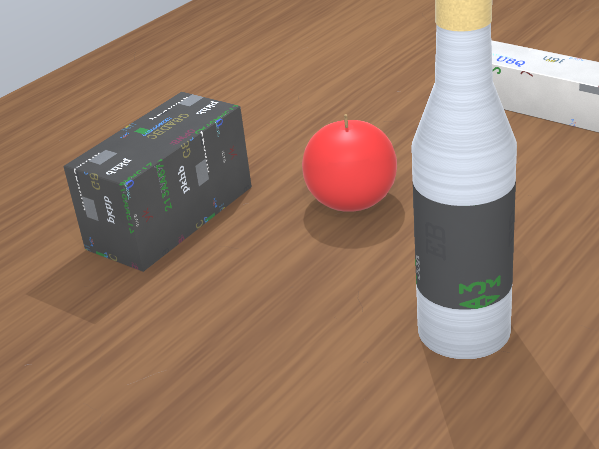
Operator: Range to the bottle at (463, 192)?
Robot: about 555 millimeters
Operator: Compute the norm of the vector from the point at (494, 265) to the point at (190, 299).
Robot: about 226 millimeters
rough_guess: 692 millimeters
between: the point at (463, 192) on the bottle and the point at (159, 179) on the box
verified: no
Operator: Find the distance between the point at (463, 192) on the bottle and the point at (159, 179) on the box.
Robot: about 256 millimeters
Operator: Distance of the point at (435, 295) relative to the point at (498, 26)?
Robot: about 527 millimeters
